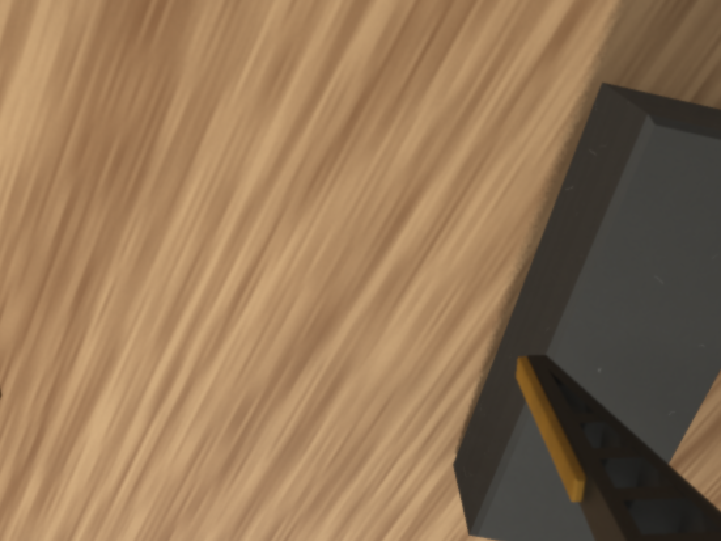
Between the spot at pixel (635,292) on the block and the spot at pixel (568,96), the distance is 0.04 meters.
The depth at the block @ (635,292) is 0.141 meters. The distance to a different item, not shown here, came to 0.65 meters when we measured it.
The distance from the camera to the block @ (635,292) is 0.141 meters.
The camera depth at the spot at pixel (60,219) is 0.156 meters.
